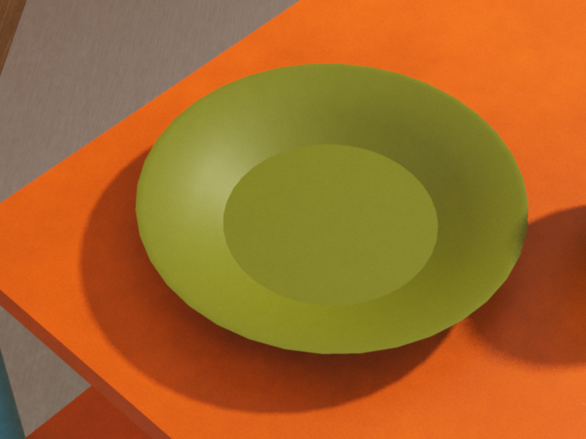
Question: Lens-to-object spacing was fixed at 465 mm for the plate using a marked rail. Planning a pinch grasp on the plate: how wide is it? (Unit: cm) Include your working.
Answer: Distance ≈ 46.5 cm (your figure)
Edges: (136, 208), (528, 208)
Span in the image = 528 − 136 = 392 px
Focal length ≈ 1290 px
True span = distance × span in the image ÷ focal length = 46.5 × 392 ÷ 1290 = 14.1 cm
